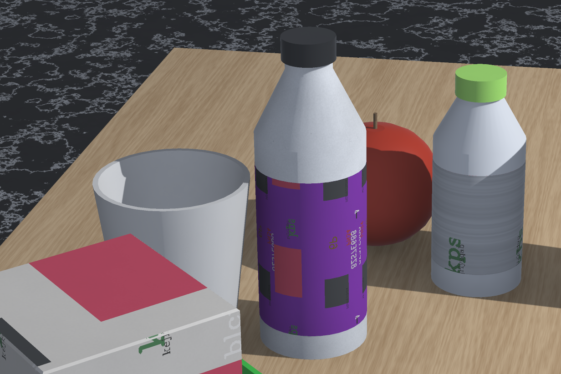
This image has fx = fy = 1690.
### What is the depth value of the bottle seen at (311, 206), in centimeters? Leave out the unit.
91.4

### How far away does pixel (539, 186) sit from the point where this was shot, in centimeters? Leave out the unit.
116.5

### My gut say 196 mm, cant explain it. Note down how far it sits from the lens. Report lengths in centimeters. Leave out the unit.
116.5

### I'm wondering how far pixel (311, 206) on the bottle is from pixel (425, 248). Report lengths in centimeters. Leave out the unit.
18.5

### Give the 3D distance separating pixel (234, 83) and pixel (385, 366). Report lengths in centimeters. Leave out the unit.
47.3

